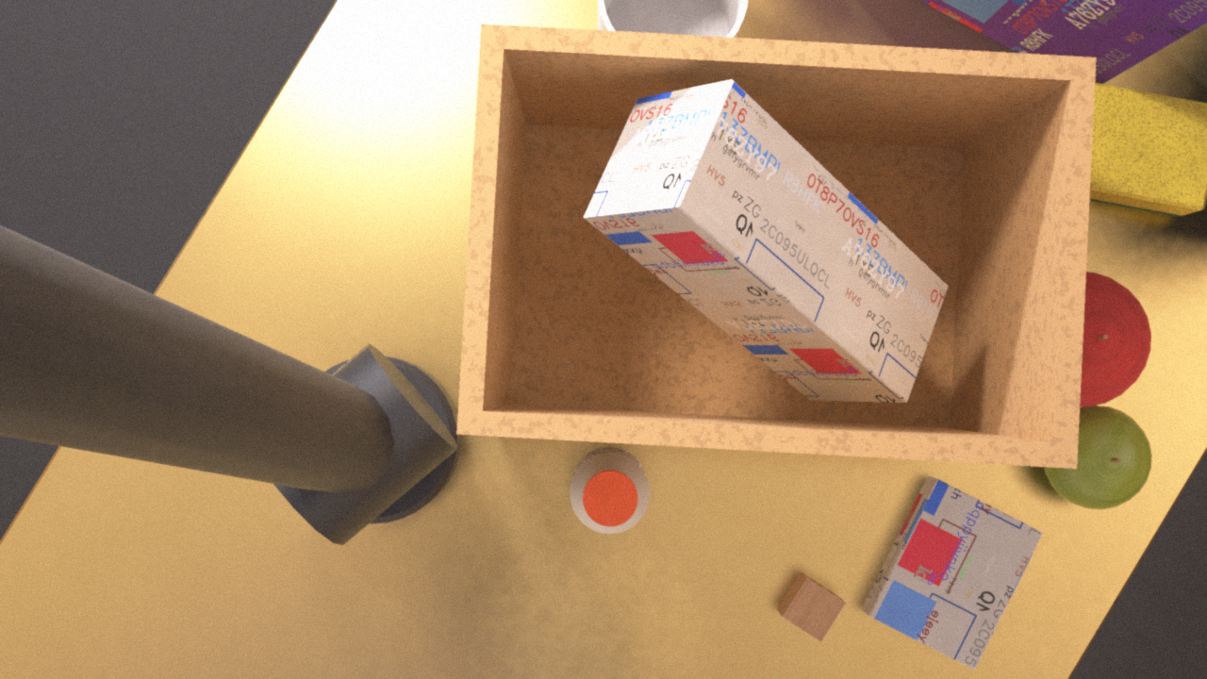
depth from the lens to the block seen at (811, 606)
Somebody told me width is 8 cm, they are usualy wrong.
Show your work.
Physical span ≈ 3.2 cm
Edges: (788, 592), (833, 621)
Span in pixels = √((833 - 788)² + (621 - 592)²) = 54 px
Focal length ≈ 1500 px
Depth = focal length × physical span / span in pixels = 1500 × 3.2 / 54 = 88.9 cm
